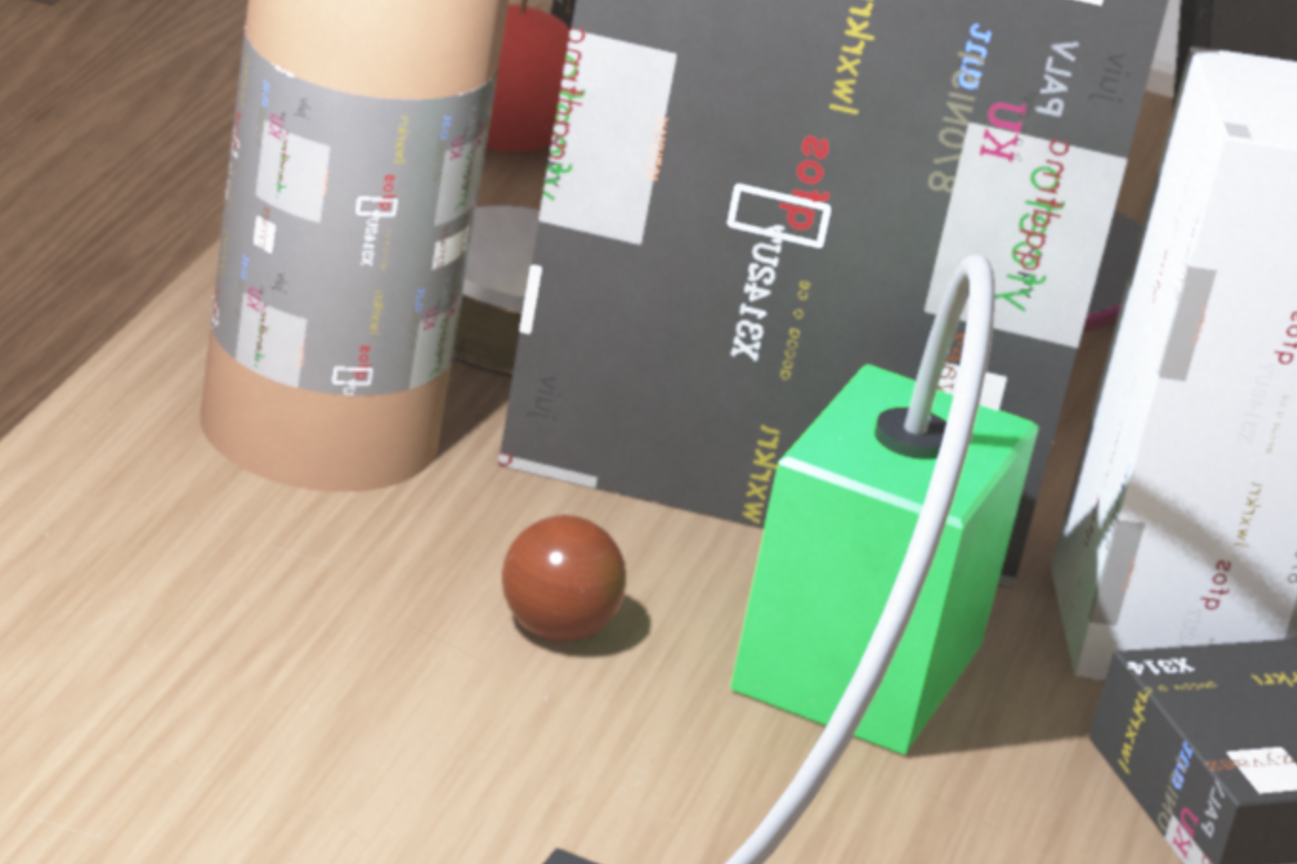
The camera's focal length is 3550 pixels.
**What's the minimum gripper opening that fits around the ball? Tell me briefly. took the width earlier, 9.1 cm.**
9.1 cm

